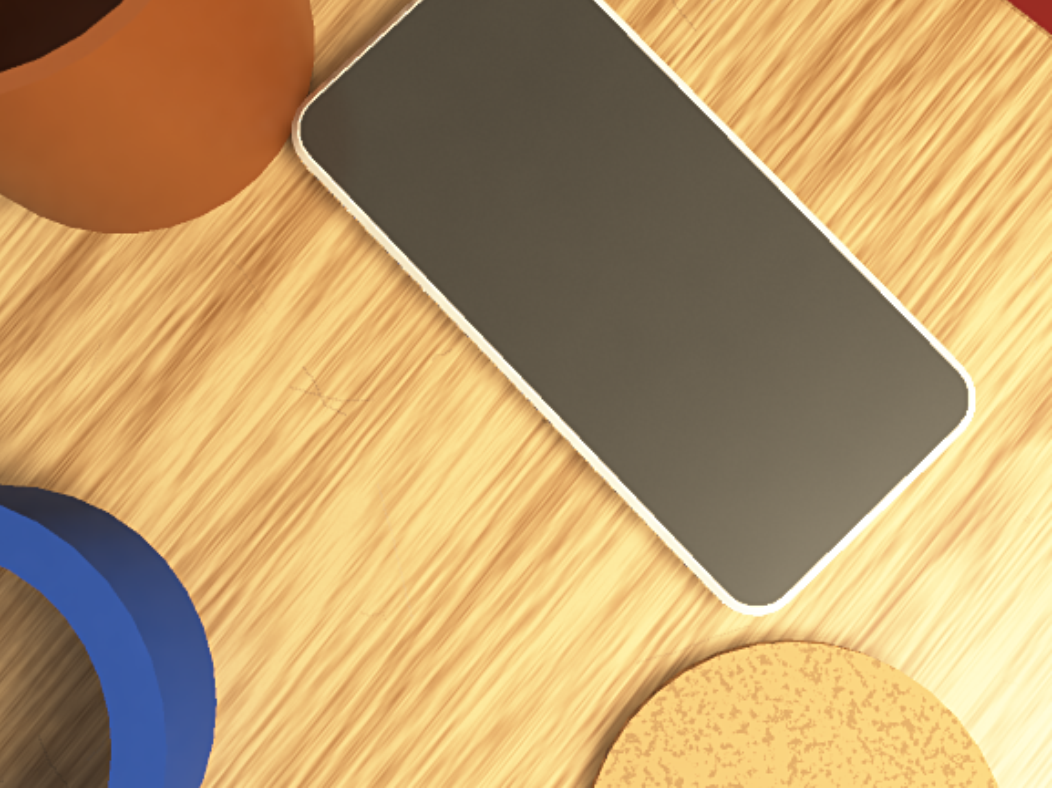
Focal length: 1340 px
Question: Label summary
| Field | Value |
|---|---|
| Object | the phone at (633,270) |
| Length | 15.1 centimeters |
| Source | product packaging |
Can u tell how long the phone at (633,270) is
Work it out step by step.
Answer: True span = 15.1 cm (from the question)
There's nothing to calculate: the length is 15.1 cm.
